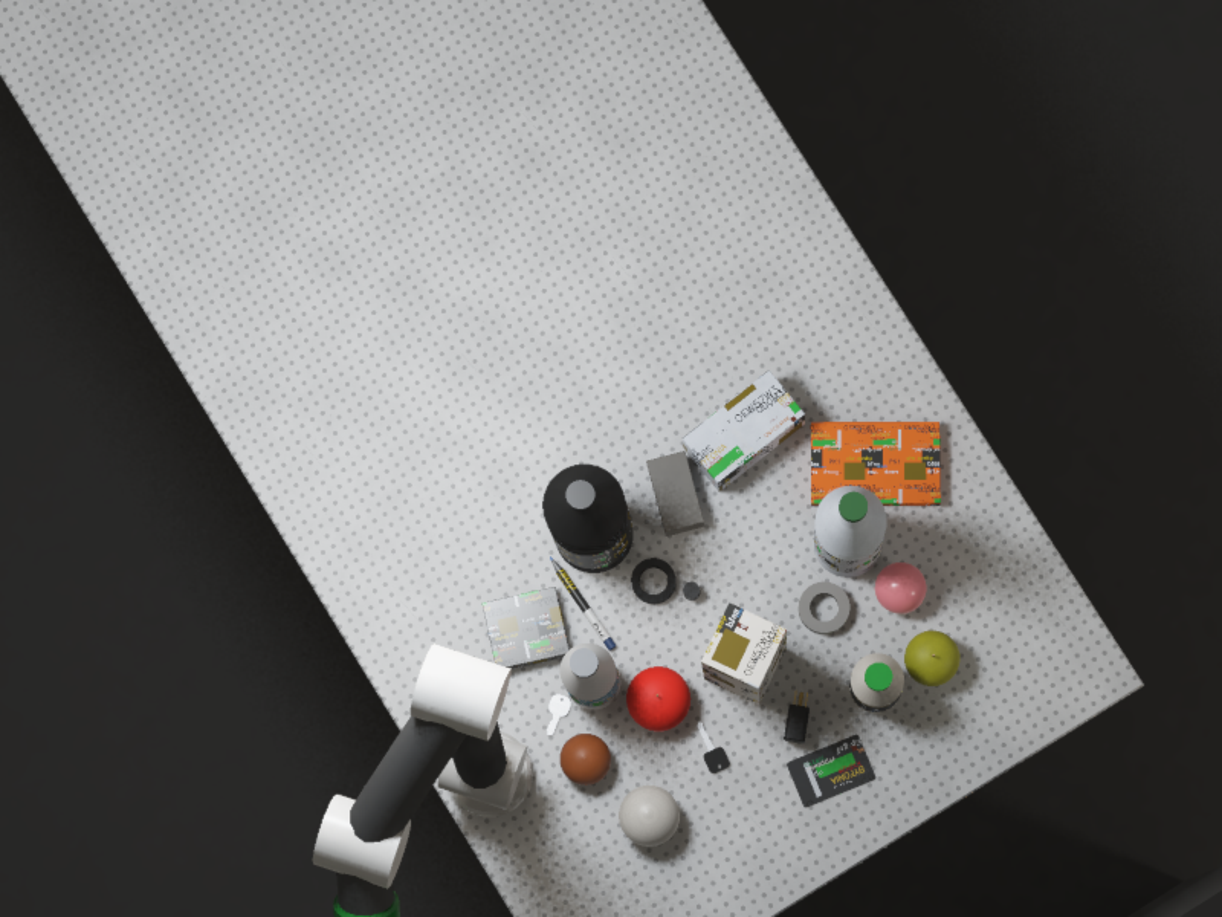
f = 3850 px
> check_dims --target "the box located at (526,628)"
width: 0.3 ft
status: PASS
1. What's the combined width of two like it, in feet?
0.6 ft
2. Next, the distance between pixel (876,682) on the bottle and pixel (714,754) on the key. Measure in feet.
approximately 0.8 ft
